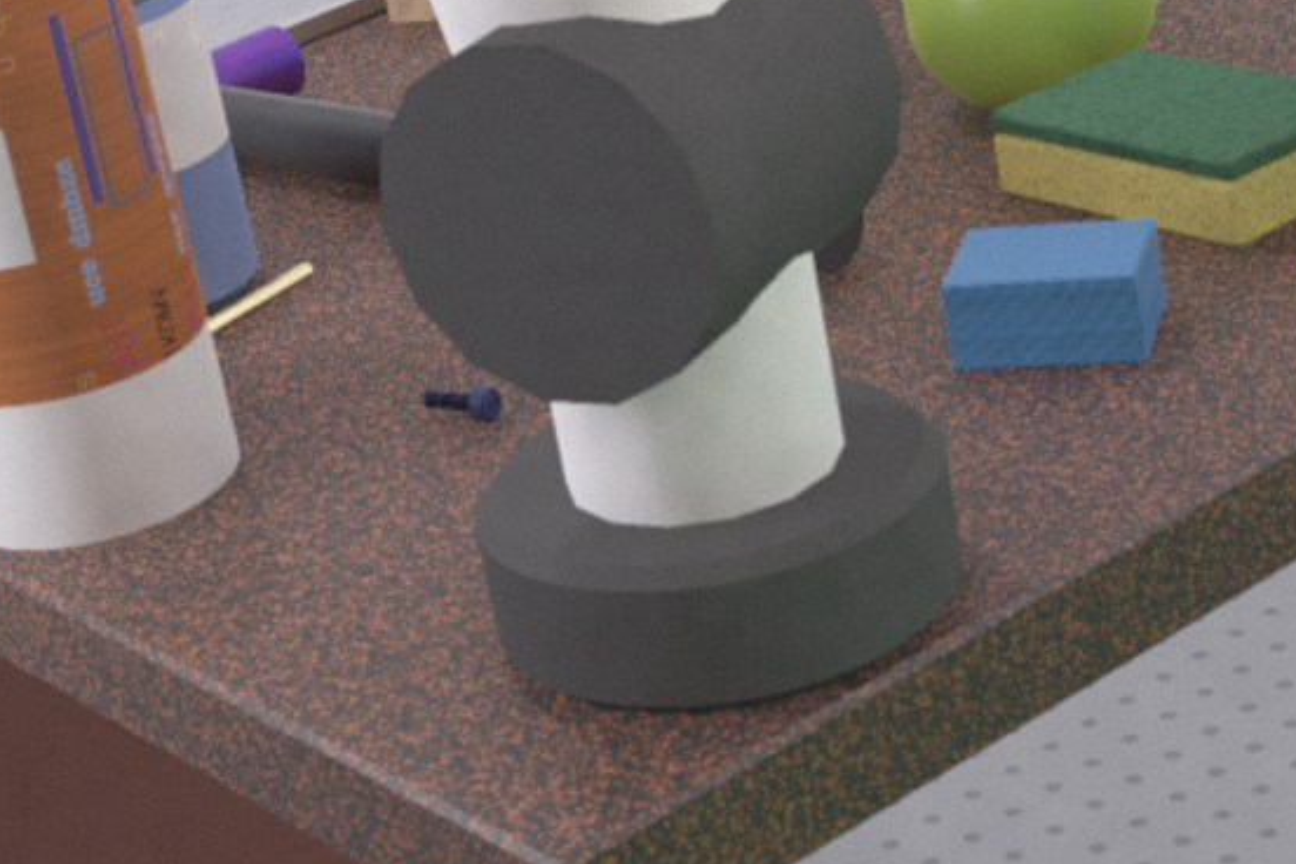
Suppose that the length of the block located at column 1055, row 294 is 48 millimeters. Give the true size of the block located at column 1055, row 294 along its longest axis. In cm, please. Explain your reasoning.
True span ≈ 4.8 cm, as given
Answer: 4.8 cm
